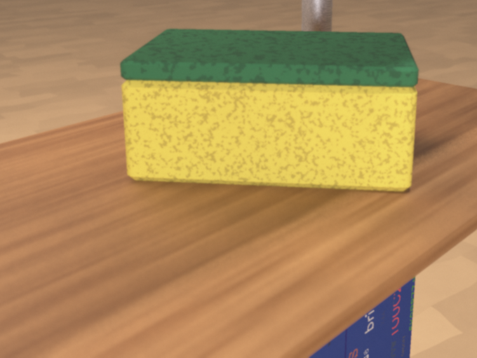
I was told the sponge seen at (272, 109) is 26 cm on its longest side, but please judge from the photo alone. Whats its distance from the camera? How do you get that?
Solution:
True span ≈ 8.8 cm
Edges: (122, 100), (415, 112)
Span in pixels = √((415 - 122)² + (112 - 100)²) = 293 px
Focal length ≈ 680 px
Depth = focal length · true span / span in pixels = 680 · 8.8 / 293 = 20.4 cm
